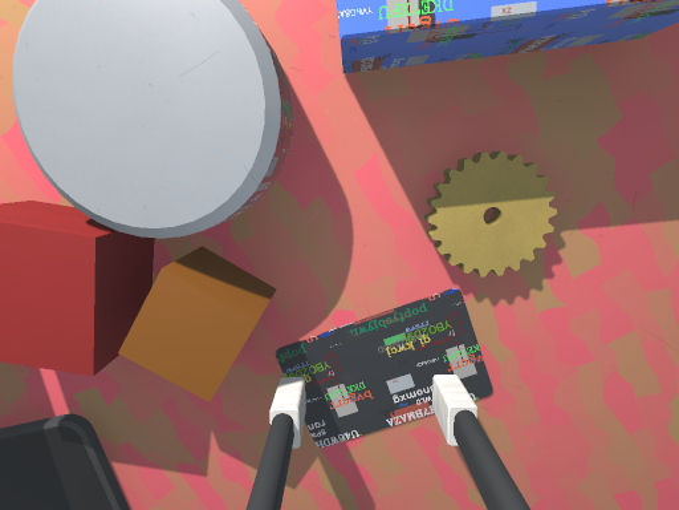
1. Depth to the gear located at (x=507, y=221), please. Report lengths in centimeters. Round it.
Approx. 15 centimeters.
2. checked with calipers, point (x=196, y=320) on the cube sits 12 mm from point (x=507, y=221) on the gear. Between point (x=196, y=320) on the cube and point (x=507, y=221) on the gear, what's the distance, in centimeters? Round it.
I think there's been a mix-up: it looks like 12 centimeters, not 12 mm.
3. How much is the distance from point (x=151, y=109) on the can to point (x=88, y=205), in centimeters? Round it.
Approx. 4 centimeters.
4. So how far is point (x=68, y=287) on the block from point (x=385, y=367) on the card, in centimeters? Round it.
Approx. 13 centimeters.
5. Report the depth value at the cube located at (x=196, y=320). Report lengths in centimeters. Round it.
Approx. 13 centimeters.
